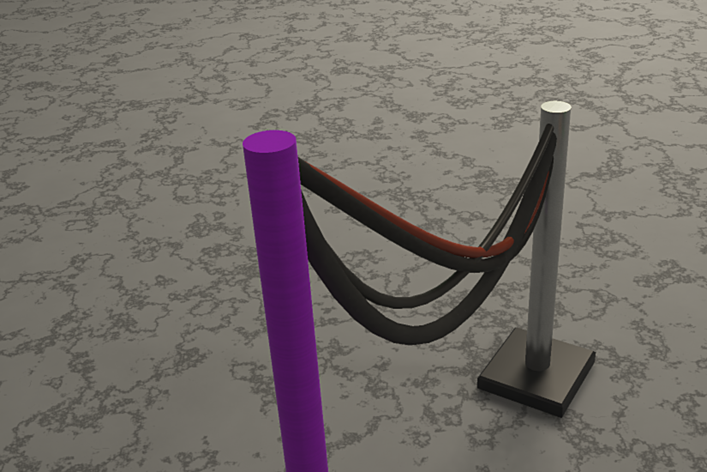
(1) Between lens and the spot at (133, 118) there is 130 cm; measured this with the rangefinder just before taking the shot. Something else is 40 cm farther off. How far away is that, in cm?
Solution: 170 cm
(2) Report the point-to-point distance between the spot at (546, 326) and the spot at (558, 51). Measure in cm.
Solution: about 85.9 cm
